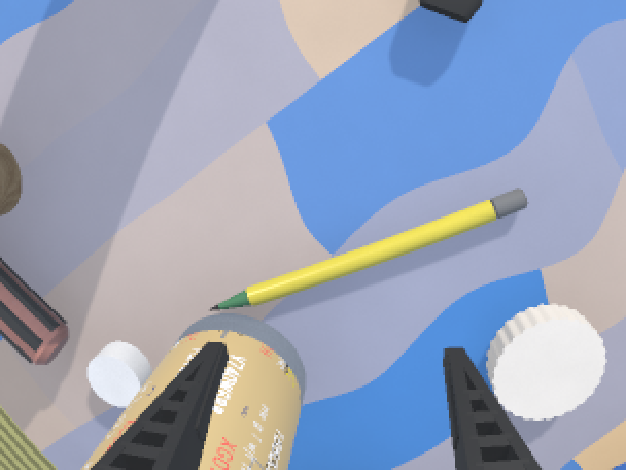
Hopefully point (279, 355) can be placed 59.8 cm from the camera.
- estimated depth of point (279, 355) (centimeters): 19.2
